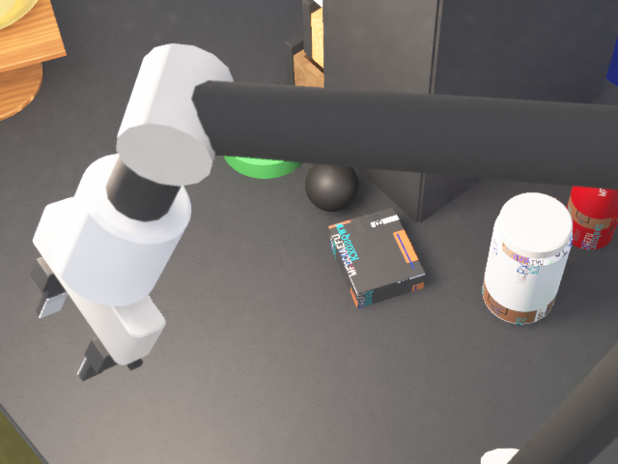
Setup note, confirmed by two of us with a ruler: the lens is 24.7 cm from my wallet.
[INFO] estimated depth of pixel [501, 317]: 110.3 cm
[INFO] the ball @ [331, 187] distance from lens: 114.8 cm
